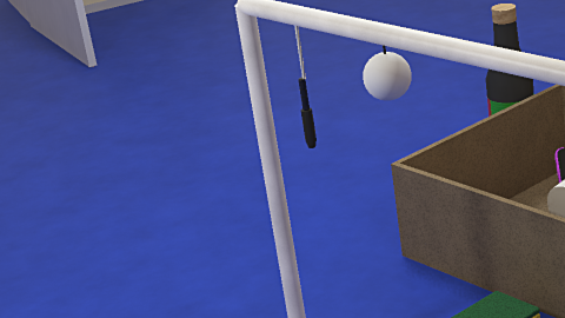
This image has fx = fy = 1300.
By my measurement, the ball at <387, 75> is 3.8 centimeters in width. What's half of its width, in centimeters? 1.9 centimeters
